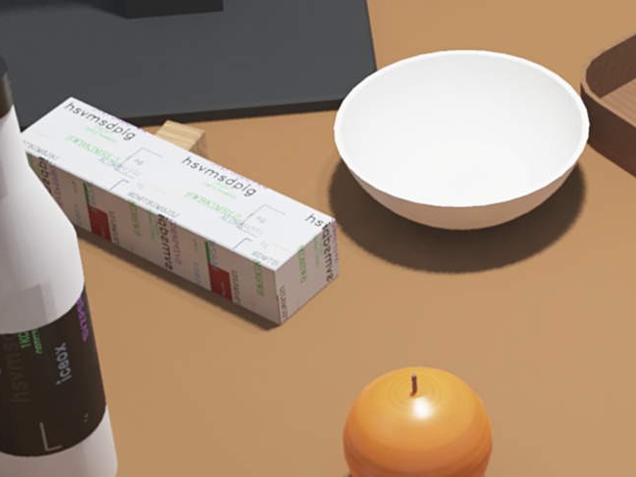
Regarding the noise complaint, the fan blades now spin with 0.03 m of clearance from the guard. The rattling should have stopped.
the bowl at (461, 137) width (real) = 0.13 m
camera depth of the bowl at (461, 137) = 1.3 m
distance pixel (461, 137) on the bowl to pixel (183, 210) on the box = 0.17 m
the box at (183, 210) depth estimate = 1.2 m
